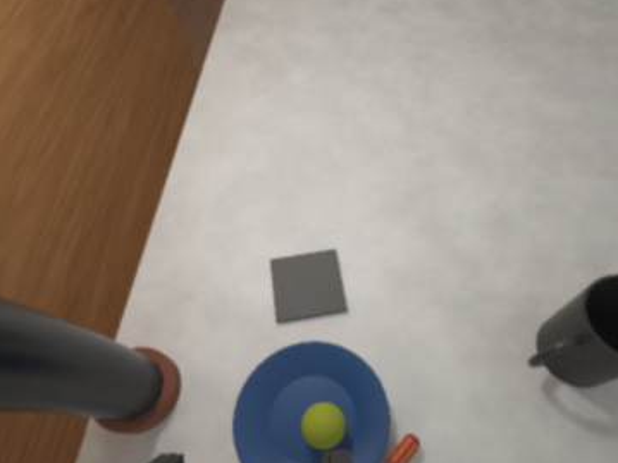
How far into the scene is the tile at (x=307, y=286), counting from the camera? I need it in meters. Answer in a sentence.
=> It's roughly 0.456m from the lens.
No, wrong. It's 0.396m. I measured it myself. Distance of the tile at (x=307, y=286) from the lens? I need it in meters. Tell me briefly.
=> Depth: 0.396m.
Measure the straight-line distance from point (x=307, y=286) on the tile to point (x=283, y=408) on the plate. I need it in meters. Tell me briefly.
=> Straight line: 0.124m.
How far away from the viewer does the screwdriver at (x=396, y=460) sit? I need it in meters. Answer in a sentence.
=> The camera is 0.284m from the screwdriver at (x=396, y=460).
